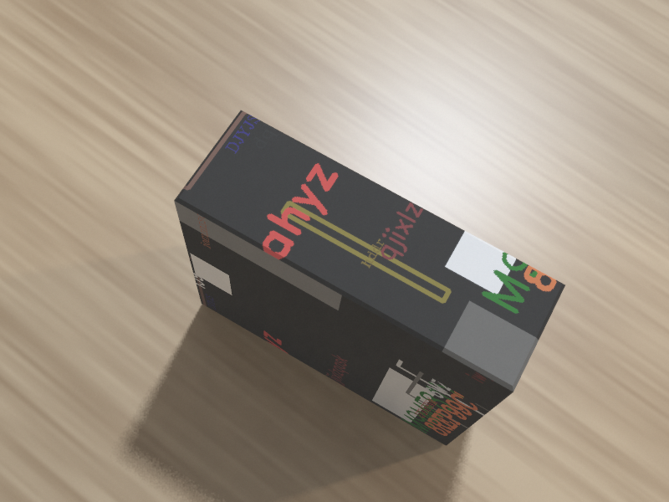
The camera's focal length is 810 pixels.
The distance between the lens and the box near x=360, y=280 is 17 cm.
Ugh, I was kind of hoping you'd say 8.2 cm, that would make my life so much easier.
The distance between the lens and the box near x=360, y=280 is 17 cm.
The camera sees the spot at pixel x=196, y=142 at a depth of 26.1 cm.
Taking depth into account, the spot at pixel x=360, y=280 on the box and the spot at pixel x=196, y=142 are 11.2 cm apart.
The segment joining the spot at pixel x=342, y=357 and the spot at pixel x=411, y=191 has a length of 7.2 cm.
